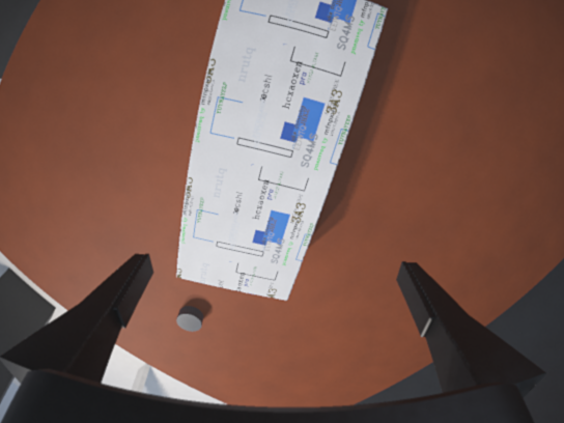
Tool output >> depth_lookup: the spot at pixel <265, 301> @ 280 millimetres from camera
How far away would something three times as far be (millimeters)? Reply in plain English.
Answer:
It works out to 840 millimetres.
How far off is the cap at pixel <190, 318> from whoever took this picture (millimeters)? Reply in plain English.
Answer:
Depth: 275 millimetres.
